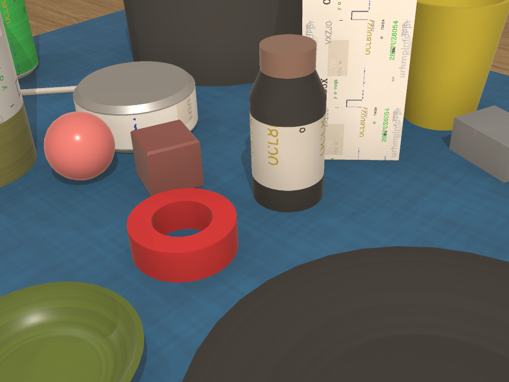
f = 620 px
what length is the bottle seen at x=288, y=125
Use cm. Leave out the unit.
9.9
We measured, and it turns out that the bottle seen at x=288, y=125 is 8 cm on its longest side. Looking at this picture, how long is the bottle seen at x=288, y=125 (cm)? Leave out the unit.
8
